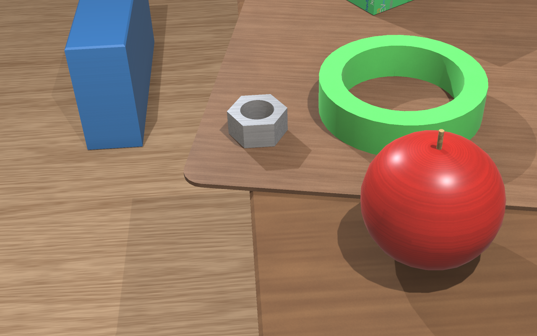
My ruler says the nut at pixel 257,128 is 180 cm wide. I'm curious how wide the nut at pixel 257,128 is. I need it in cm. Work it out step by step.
180 cm can't be right, so I'll go by the picture.
Depth ≈ 45.5 cm
Edge pixels: (228, 122), (287, 119)
Apparent size = sqrt((287 - 228)^2 + (122 - 119)^2) = 59 px
Focal length ≈ 740 px
Actual size = depth * apparent size / focal length = 45.5 * 59 / 740 = 3.6 cm
